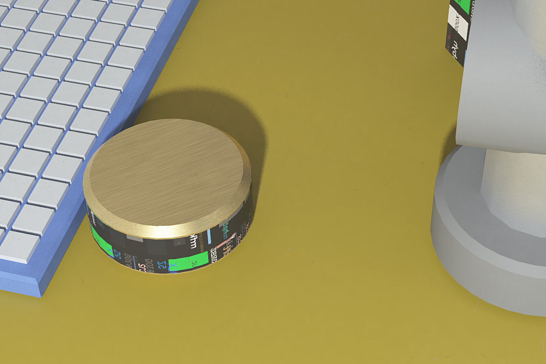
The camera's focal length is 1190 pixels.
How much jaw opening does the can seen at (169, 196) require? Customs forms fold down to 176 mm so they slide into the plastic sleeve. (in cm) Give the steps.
Distance from the camera ≈ 58.8 cm
Edge pixels: (86, 210), (251, 182)
Span in the image = √((251 − 86)² + (210 − 182)²) = 167 px
Actual span = distance from the camera × span in the image / focal length = 58.8 × 167 / 1190 = 8.3 cm
